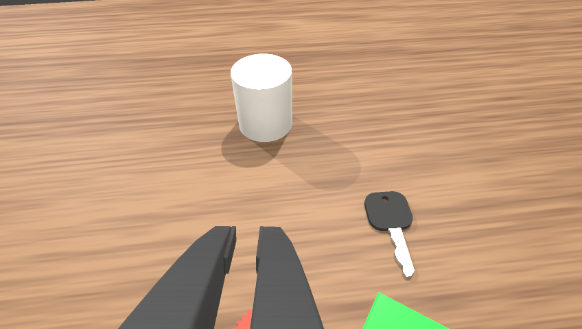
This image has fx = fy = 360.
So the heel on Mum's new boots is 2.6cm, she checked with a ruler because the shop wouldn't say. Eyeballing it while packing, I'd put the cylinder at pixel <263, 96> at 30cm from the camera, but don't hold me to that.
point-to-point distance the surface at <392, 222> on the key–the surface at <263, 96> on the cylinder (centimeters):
11
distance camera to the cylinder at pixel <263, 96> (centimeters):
23
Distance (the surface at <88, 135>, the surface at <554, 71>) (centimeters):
39
